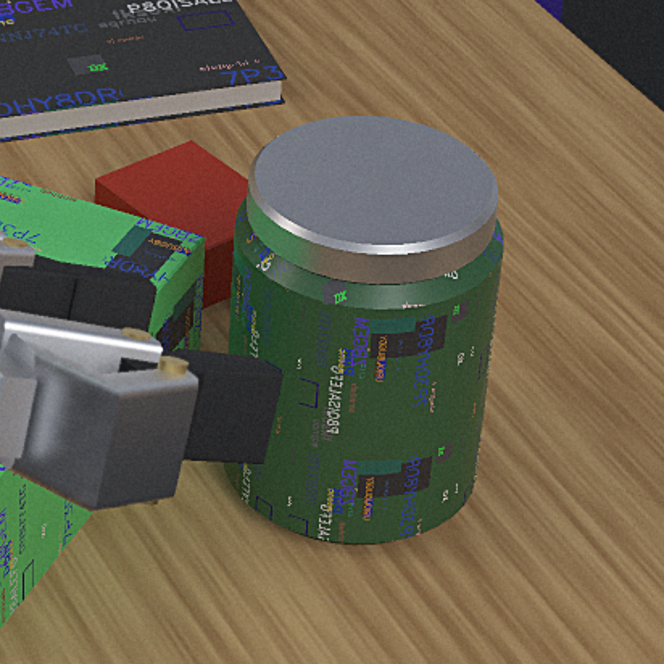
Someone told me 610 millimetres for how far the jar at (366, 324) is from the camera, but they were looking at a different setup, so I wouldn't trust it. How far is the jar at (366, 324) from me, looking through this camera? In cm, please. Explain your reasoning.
Actual span ≈ 8.2 cm
Edges: (230, 314), (490, 345)
Apparent span = √((490 − 230)² + (345 − 314)²) = 262 px
Focal length ≈ 2700 px
Depth = focal length × actual span / apparent span = 2700 × 8.2 / 262 = 84.5 cm
